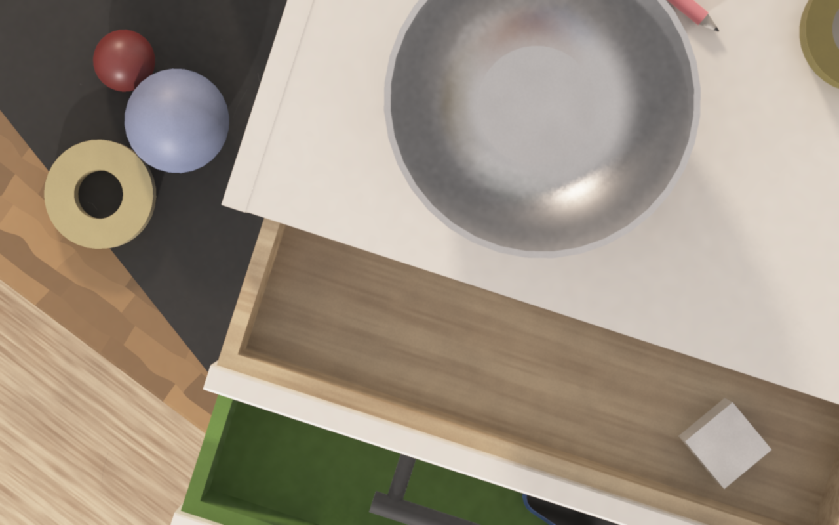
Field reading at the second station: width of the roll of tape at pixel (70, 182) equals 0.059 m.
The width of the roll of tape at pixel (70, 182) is 0.059 m.
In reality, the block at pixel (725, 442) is 0.025 m wide.
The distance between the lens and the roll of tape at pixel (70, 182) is 1.264 m.
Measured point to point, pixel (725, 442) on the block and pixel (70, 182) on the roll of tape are 0.447 m apart.
